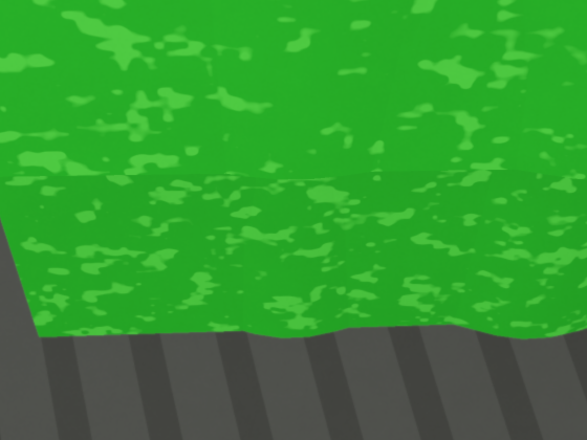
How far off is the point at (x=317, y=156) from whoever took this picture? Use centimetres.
about 29.5cm

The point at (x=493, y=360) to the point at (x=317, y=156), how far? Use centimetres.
about 31cm

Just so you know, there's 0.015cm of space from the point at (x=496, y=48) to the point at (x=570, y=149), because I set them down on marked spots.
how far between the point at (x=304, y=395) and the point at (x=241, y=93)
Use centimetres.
about 31.6cm

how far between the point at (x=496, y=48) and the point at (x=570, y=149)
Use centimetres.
It looks closer to 3.4cm, so I'd double-check that 0.015cm.

